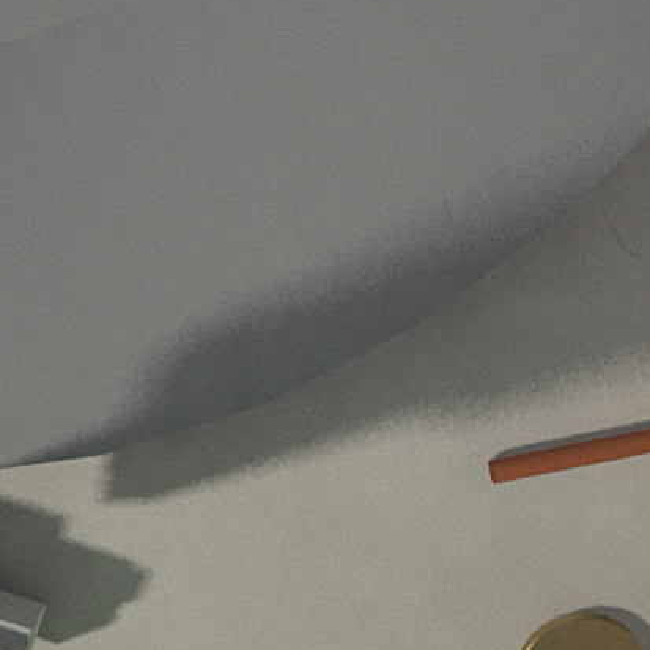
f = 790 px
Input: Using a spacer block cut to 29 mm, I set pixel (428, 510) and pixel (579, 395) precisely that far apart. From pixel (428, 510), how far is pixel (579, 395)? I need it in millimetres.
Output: 29 mm.
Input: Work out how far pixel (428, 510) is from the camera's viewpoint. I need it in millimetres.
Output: 124 mm.
